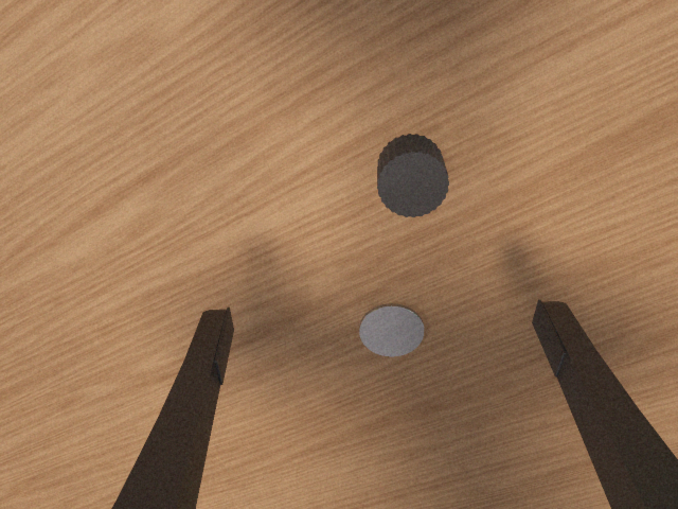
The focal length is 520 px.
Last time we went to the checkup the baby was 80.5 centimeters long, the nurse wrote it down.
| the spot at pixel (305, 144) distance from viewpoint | 16 centimeters. |
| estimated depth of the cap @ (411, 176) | 14.7 centimeters. |
